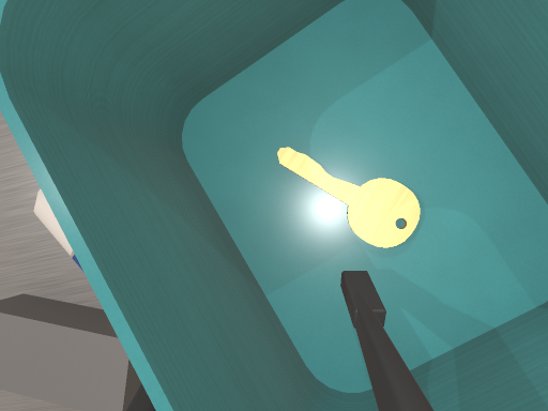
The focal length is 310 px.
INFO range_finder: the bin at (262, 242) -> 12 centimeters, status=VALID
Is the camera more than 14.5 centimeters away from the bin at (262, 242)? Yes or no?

no

